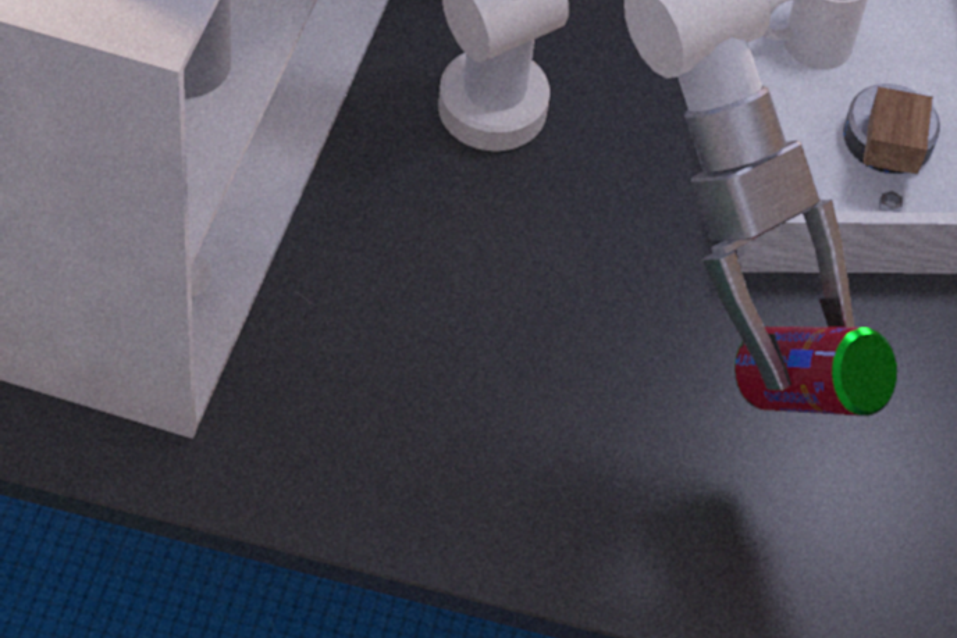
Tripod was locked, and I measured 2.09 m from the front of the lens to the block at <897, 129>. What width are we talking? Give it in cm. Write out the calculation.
Distance from the camera ≈ 209.0 cm (from the question)
Endpoints: (869, 125), (927, 135)
Size in the image = sqrt((927 - 869)^2 + (135 - 125)^2) = 59 px
Focal length ≈ 2360 px
Real size = distance from the camera * size in the image / focal length = 209.0 * 59 / 2360 = 5.2 cm
